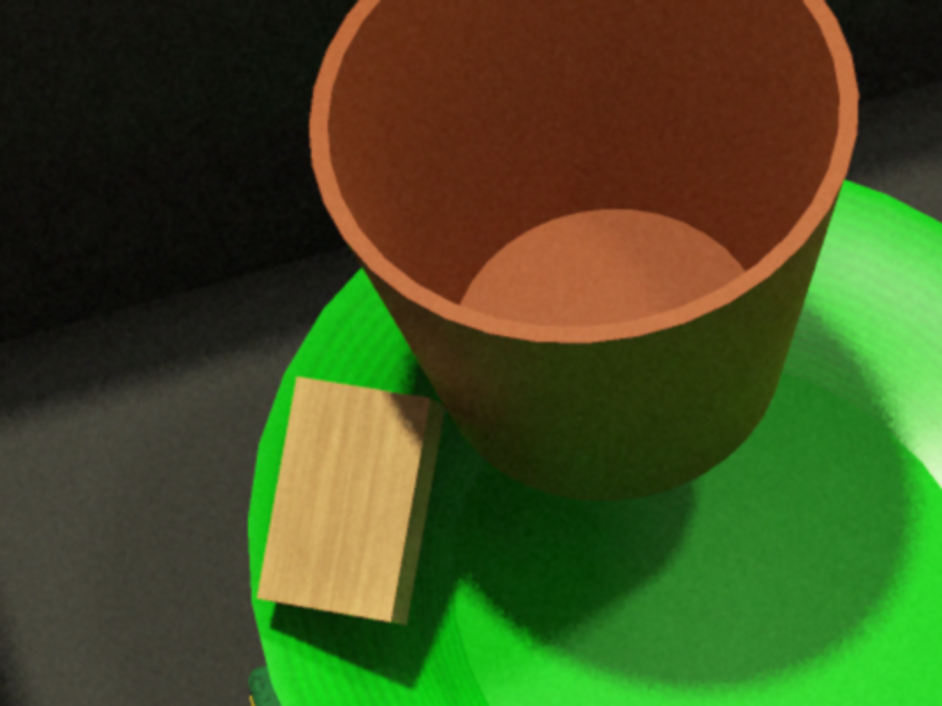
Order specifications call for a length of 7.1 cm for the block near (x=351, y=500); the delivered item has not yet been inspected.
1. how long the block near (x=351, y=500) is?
4 cm
